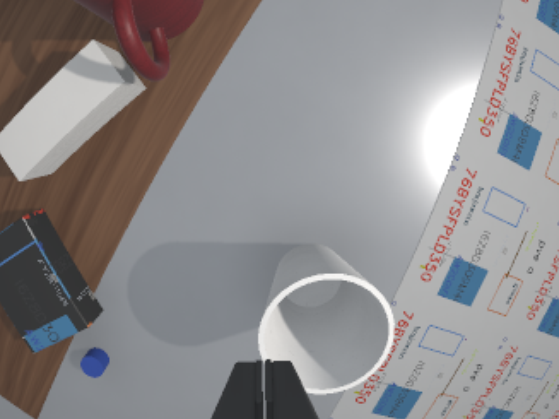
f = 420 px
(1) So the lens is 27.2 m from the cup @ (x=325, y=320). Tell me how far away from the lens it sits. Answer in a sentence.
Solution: About 27.2 cm, going by the photo. Is 27.2 m a typo?
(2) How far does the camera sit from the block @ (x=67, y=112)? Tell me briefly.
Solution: Around 22 cm.
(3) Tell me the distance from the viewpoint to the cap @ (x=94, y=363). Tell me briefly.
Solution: Estimated at 28.5 cm.
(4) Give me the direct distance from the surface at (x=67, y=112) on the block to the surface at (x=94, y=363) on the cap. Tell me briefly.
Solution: Around 19.1 cm, point to point.
